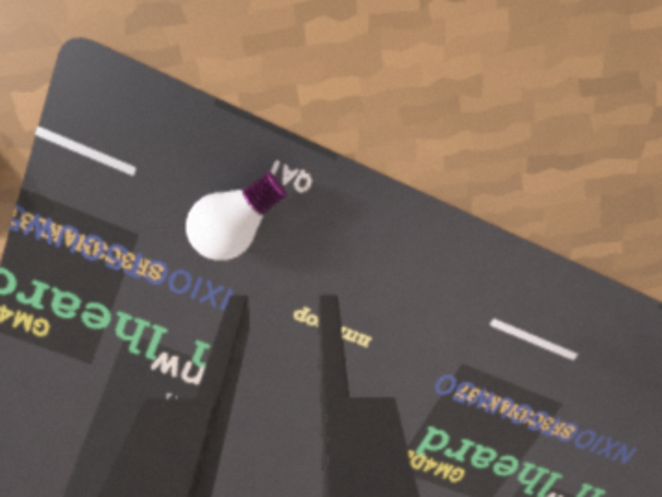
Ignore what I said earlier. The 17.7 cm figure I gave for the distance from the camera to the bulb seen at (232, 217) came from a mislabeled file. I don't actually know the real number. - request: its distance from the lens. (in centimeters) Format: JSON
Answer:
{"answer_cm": 21.6}
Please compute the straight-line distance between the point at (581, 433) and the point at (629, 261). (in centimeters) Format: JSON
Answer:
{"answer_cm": 12.6}
